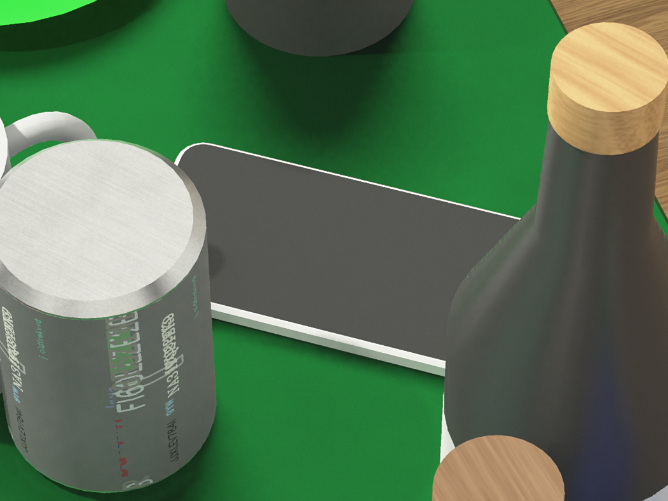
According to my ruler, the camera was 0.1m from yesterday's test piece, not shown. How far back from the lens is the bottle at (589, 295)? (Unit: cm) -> Looks like 80.3 centimetres.
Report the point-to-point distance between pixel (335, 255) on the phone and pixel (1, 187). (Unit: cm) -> Straight line: 15.7 centimetres.
